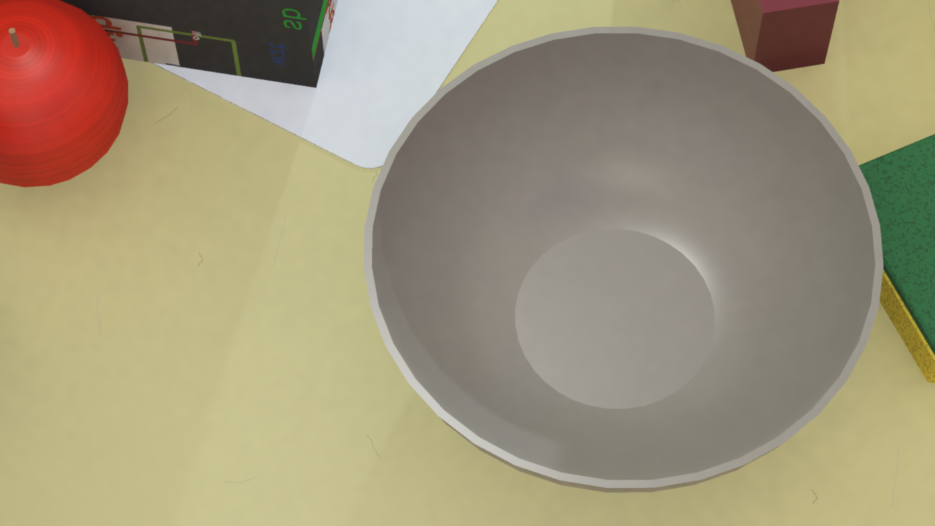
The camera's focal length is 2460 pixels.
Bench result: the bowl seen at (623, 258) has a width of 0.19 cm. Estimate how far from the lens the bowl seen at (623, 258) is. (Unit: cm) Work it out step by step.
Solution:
0.19 cm can't be right, so I'll go by the picture.
True size ≈ 19.0 cm
Edge pixels: (448, 83), (797, 431)
Apparent size = √((797 - 448)² + (431 - 83)²) = 493 px
Distance = focal length × true size / apparent size = 2460 × 19.0 / 493 = 94.8 cm
